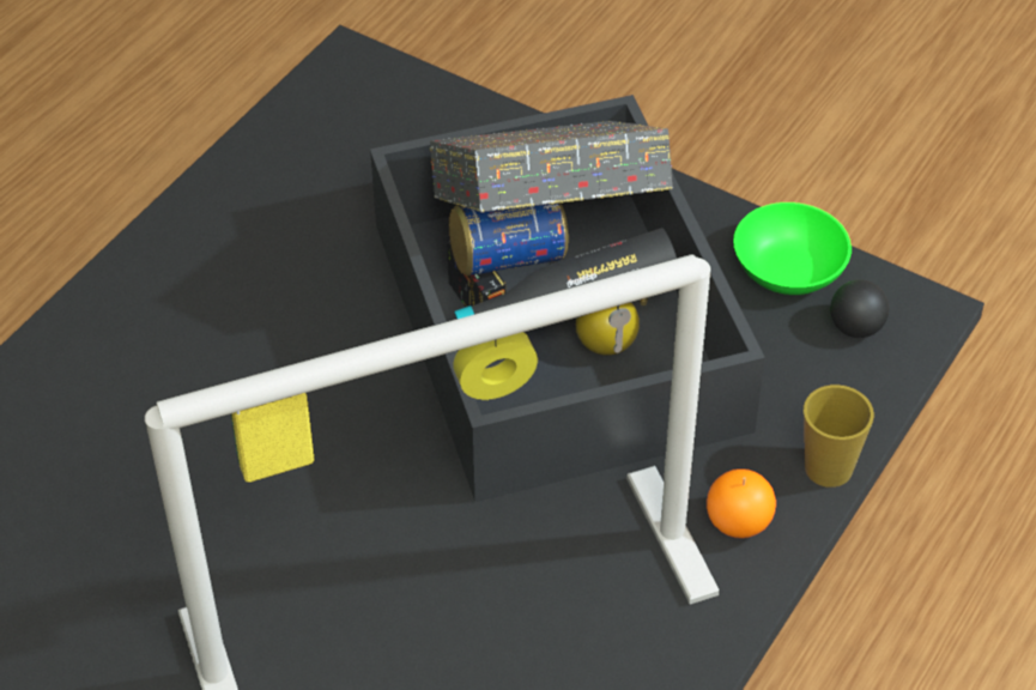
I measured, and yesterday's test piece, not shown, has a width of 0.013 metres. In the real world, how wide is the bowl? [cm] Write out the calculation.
Distance ~ 226.9 cm
Opposite edges: (735, 248), (850, 248)
Span in pixels = 850 - 735 = 115 px
Focal length ~ 2070 px
Actual span = distance * span in pixels / focal length = 226.9 * 115 / 2070 = 12.6 cm
